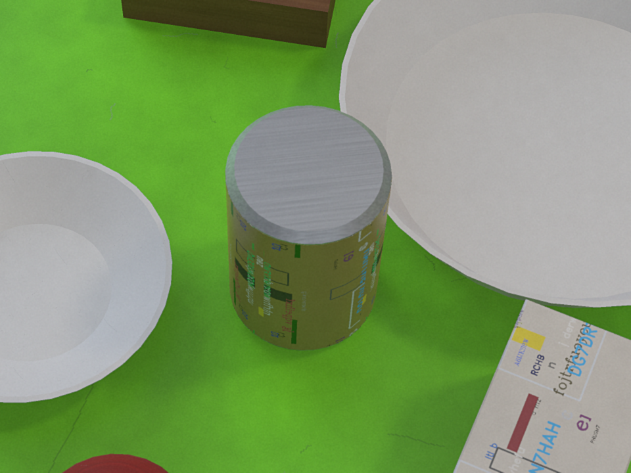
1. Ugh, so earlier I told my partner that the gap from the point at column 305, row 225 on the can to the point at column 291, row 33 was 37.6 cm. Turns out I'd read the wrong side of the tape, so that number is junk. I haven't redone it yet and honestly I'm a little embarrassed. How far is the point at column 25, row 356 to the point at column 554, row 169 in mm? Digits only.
292
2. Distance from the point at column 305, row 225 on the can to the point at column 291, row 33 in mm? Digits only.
214
